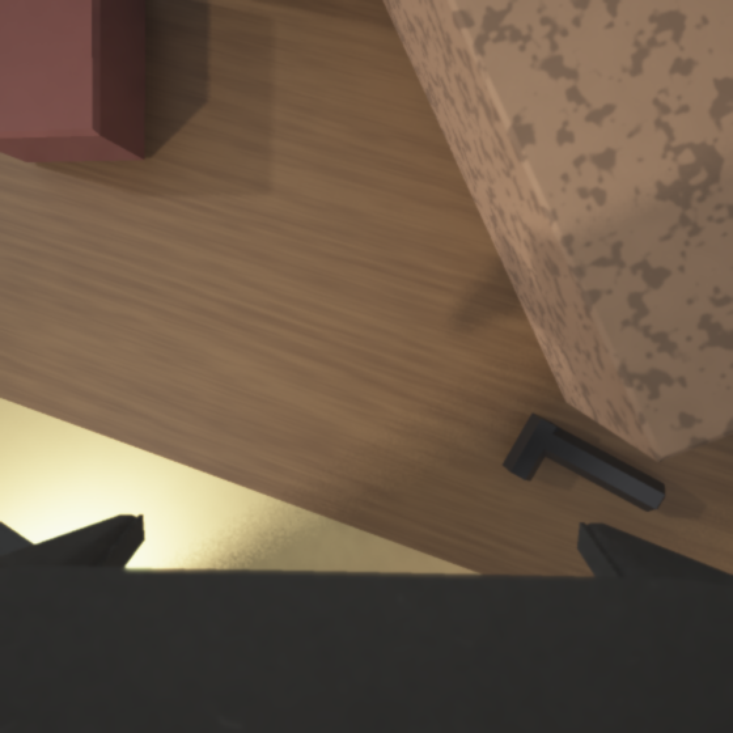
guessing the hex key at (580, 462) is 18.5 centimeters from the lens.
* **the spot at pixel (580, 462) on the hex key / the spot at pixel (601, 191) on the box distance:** 9.7 centimeters
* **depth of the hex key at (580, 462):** 16.7 centimeters
